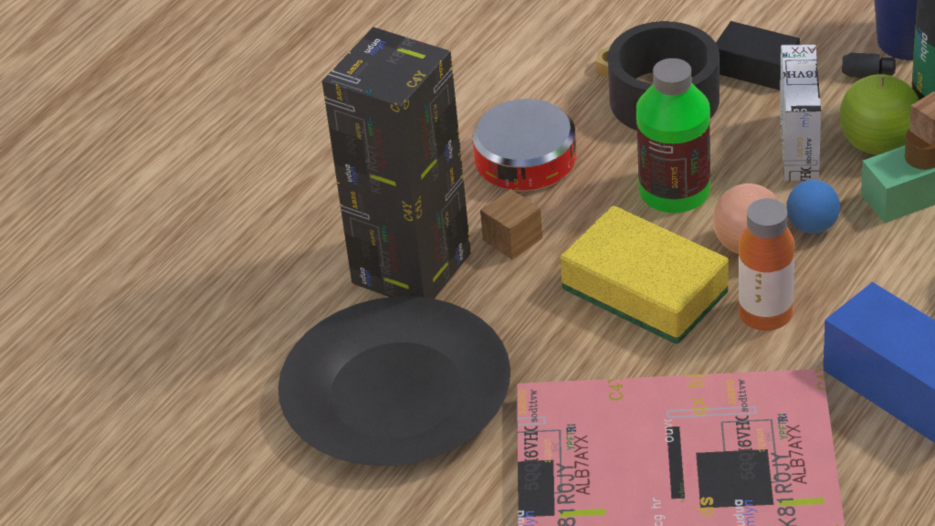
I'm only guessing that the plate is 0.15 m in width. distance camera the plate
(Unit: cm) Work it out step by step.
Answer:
True span ≈ 17.3 cm
Edge pixels: (278, 397), (510, 364)
Apparent span = √((510 − 278)² + (397 − 364)²) = 234 px
Focal length ≈ 2380 px
Distance from the camera = focal length × true span ÷ apparent span = 2380 × 17.3 ÷ 234 = 176.0 cm
